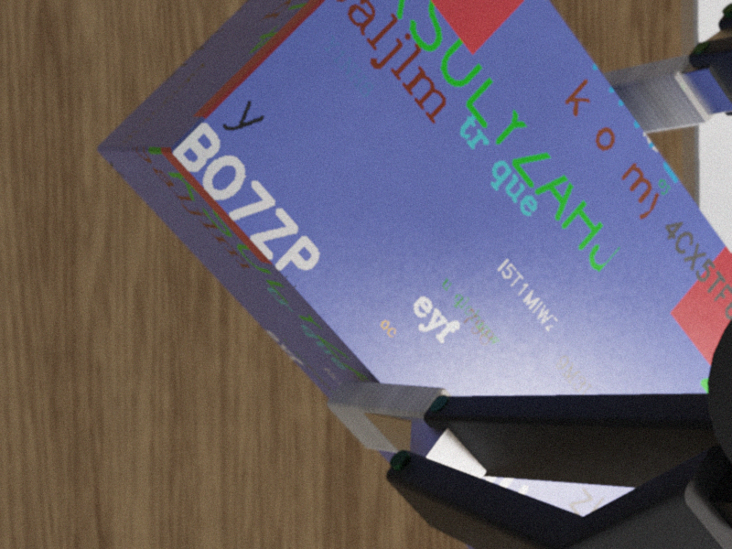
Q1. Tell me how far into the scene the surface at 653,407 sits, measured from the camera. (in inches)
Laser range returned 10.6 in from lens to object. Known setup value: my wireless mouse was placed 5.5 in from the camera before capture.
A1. It's 10.6 in away.

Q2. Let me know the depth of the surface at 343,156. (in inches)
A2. 13.7 in from the camera.

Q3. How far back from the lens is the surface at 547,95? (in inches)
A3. The camera is 14.7 in from the surface at 547,95.

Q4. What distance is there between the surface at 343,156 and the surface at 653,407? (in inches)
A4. 4.6 in

